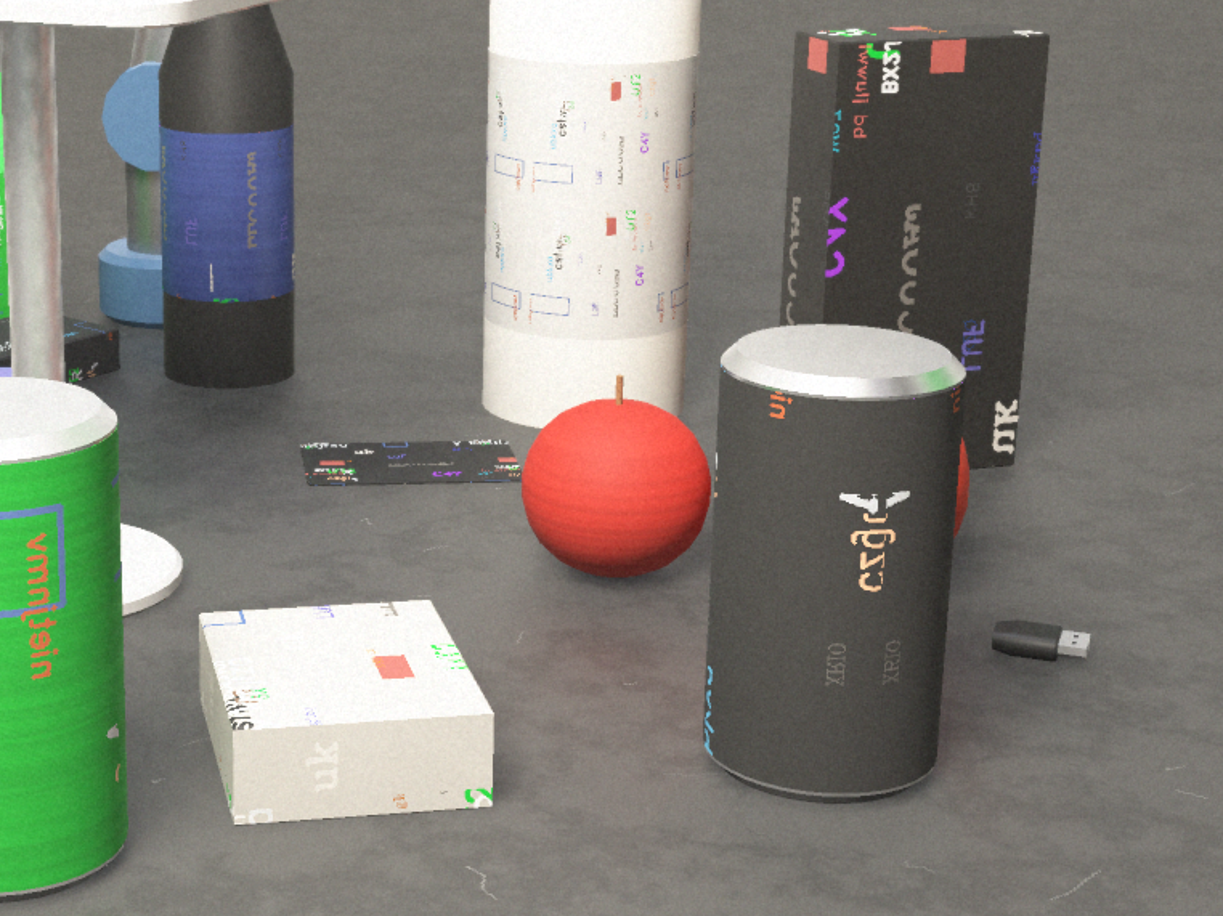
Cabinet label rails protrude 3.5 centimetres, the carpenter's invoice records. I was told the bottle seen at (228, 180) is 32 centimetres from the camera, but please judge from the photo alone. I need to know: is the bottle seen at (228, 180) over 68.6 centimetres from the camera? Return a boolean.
True
